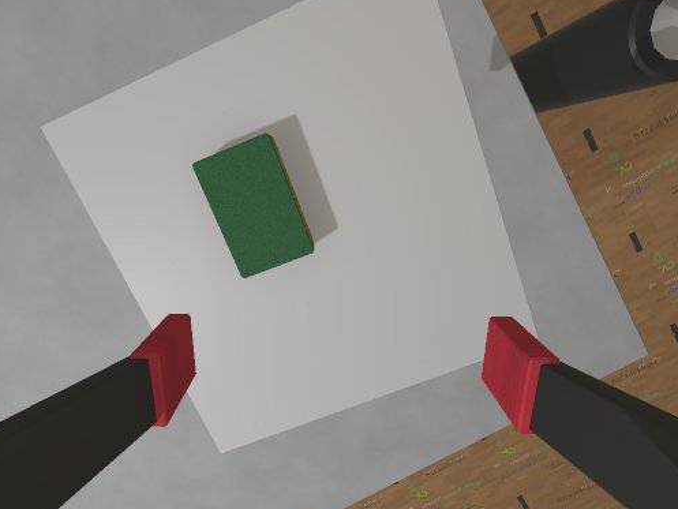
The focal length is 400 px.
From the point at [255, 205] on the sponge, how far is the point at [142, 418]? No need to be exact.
around 27 cm
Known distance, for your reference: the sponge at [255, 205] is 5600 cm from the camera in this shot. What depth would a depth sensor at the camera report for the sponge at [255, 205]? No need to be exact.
Roughly 36 cm. The 5600 cm figure must have the wrong number or unit.
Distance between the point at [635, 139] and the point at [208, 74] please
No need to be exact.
around 140 cm
